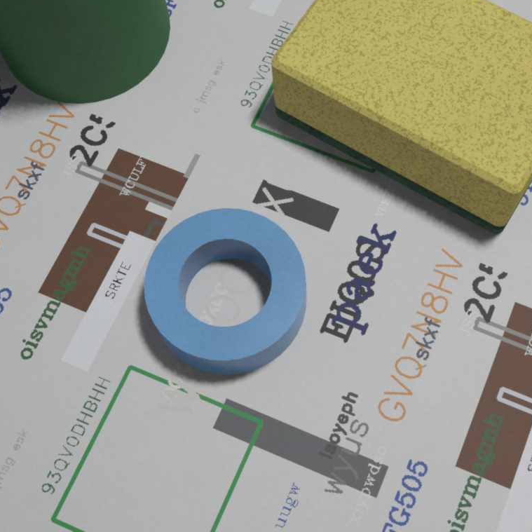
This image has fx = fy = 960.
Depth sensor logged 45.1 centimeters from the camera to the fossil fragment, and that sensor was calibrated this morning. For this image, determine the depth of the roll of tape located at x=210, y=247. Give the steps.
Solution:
Actual size ~ 5.5 cm
Edge pixels: (155, 326), (300, 254)
Size in the image = sqrt((300 - 155)**2 + (326 - 254)**2) = 162 px
Depth = focal length * actual size / size in the image = 960 * 5.5 / 162 = 32.6 cm
